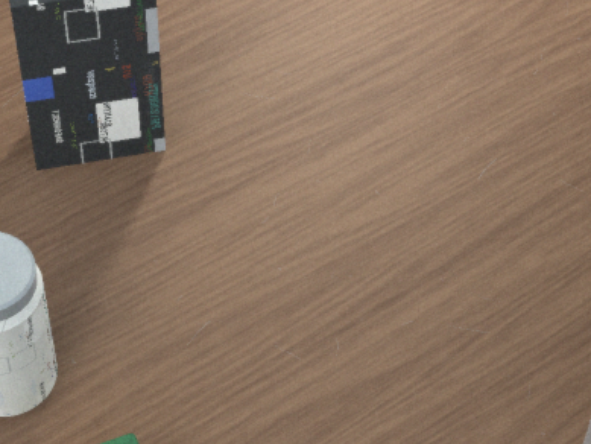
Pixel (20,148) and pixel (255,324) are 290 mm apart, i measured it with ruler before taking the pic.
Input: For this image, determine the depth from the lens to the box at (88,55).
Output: The box at (88,55) is at a depth of 1416 mm.
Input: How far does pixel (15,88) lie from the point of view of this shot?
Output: Relative to the camera, pixel (15,88) sits at a depth of 1582 mm.
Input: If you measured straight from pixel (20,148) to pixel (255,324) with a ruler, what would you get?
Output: Between pixel (20,148) and pixel (255,324), the distance is 290 mm.
